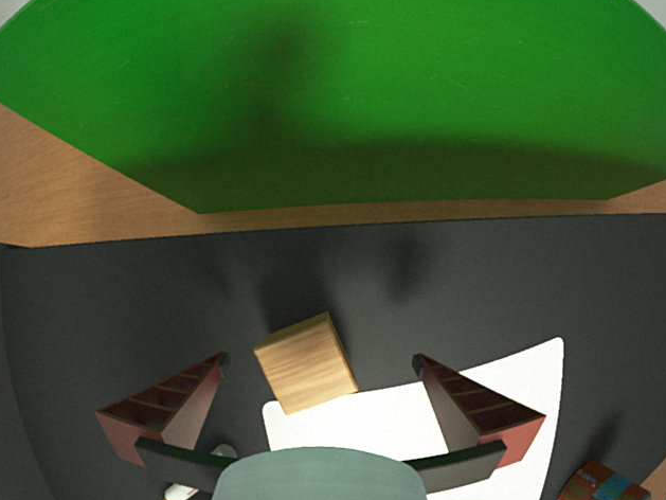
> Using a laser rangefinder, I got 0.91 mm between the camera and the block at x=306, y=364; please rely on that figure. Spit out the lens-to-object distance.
About 148 mm, going by the photo. Is 0.91 mm a typo?
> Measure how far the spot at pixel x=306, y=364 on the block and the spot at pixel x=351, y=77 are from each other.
about 324 mm
